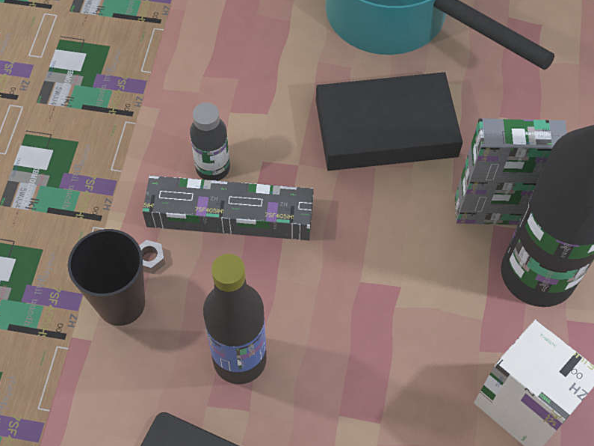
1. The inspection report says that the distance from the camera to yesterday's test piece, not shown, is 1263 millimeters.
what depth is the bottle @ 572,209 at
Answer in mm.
902 millimeters
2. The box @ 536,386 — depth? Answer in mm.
913 millimeters
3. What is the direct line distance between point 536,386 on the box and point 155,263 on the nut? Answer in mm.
445 millimeters
